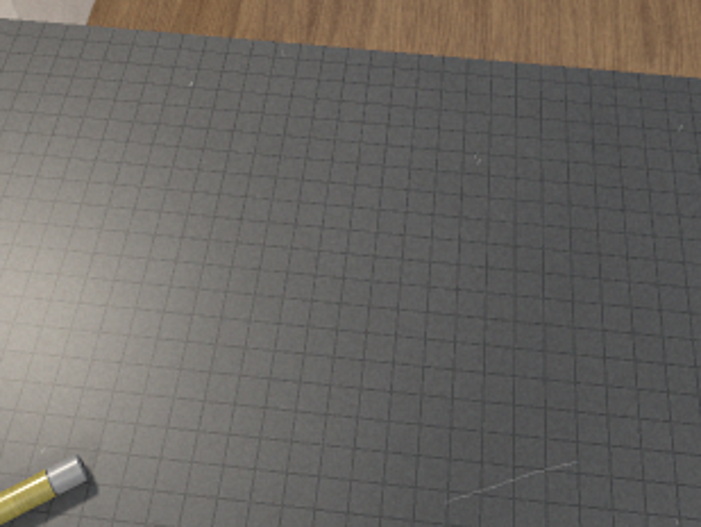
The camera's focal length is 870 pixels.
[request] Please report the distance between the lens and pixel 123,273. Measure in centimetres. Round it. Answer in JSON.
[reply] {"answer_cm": 42}
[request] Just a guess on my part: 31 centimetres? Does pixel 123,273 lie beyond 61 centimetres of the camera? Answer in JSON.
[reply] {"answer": false}
